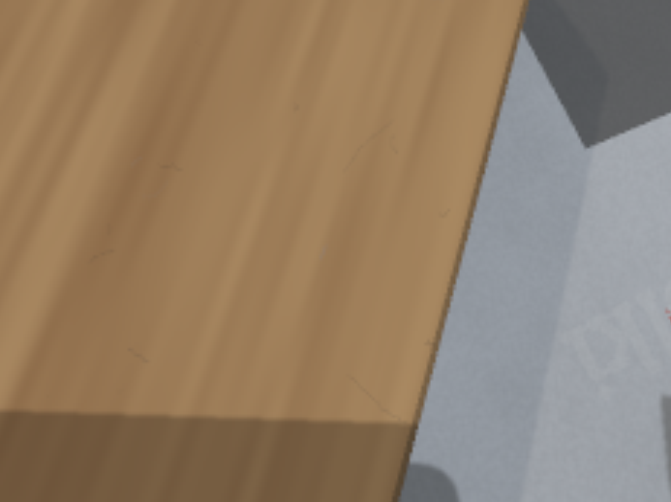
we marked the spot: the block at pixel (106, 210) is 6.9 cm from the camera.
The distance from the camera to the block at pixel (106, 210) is 6.9 cm.
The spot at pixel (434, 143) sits 8 cm from the camera.
